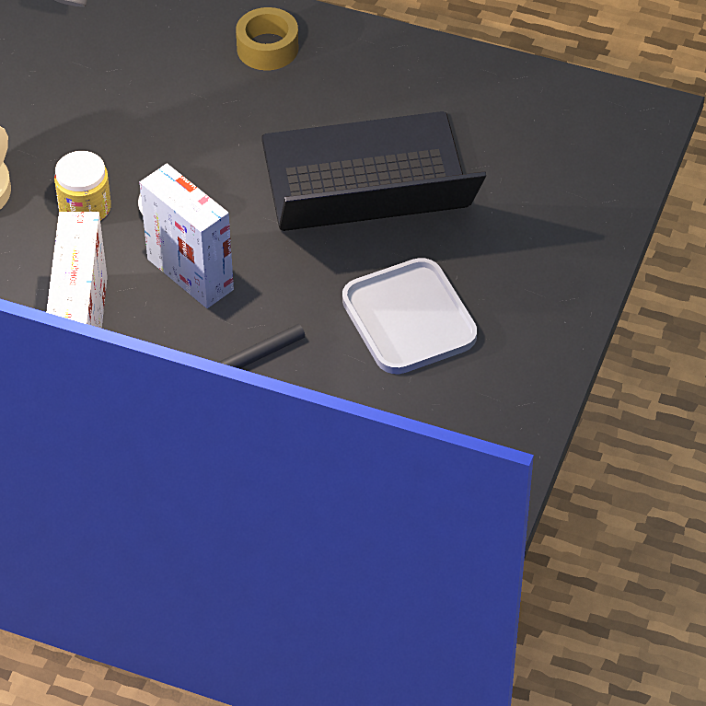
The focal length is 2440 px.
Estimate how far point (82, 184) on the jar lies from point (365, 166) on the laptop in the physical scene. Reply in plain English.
The 3D distance between point (365, 166) on the laptop and point (82, 184) on the jar comes to 0.49 m.
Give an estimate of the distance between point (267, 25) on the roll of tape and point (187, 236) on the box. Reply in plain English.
The 3D distance between point (267, 25) on the roll of tape and point (187, 236) on the box comes to 0.64 m.
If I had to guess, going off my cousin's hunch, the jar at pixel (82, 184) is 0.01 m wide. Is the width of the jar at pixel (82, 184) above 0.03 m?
yes
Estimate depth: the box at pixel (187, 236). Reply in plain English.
The box at pixel (187, 236) has a depth from the camera of 3.86 m.
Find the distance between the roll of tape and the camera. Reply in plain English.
The depth of the roll of tape is 4.34 m.
